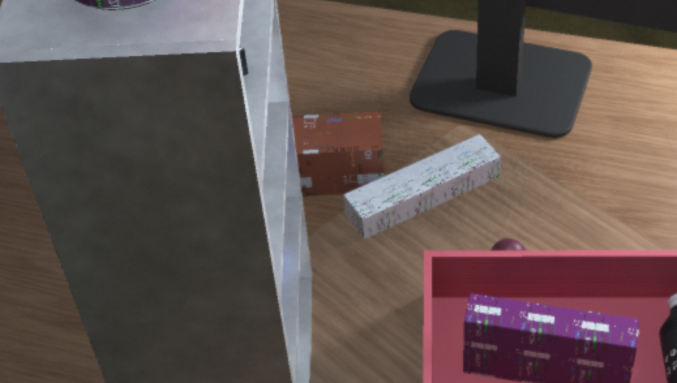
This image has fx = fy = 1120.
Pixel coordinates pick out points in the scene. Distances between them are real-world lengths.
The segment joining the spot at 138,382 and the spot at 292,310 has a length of 16.7 cm.
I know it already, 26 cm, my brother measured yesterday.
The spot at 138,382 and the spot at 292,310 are 26 cm apart.
